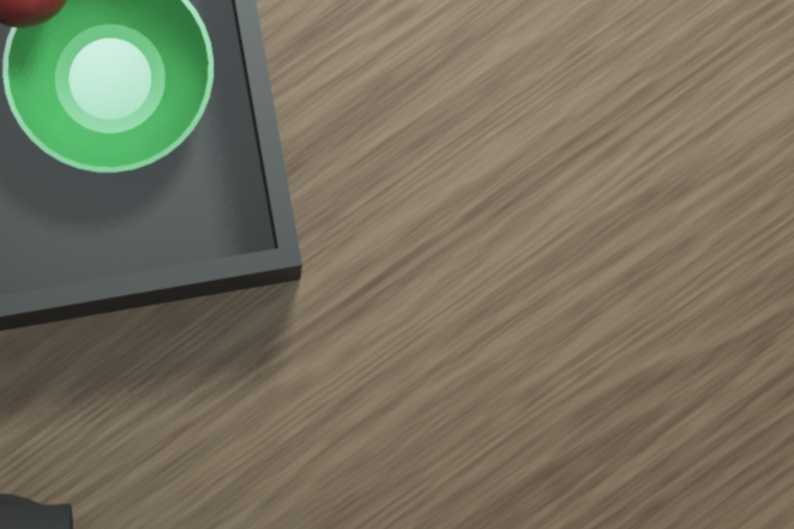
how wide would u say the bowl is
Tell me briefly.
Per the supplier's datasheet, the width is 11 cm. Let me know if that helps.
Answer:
Based on your figure, 11 cm.
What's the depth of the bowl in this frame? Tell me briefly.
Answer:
The camera is 232 cm from the bowl.
